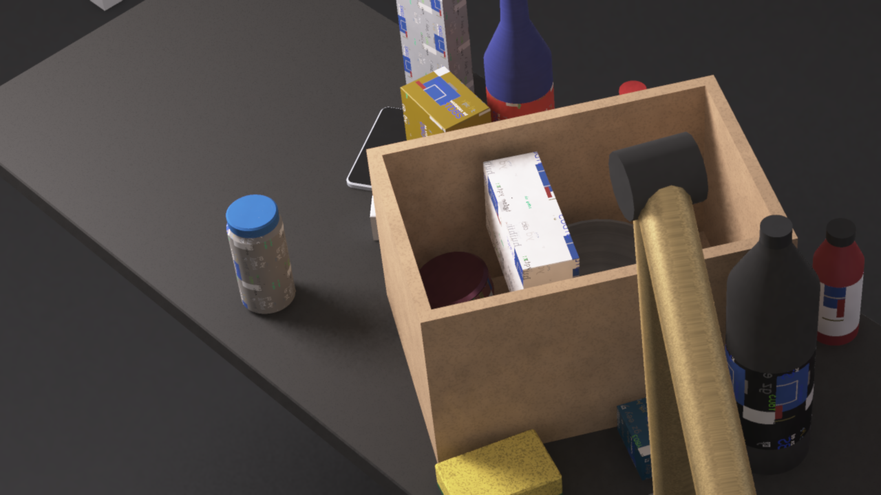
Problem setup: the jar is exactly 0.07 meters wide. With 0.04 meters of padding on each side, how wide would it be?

0.15 meters

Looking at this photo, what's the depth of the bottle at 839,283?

~2.52 meters

